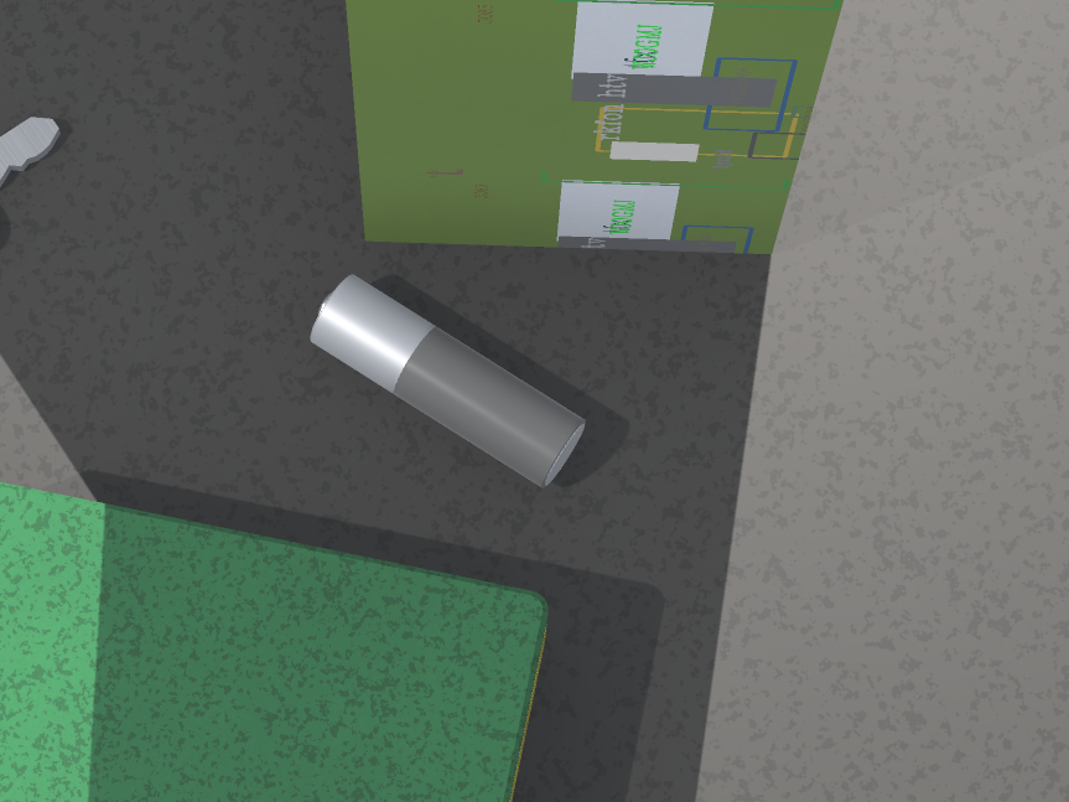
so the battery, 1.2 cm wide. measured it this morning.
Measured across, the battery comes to 1.2 cm.
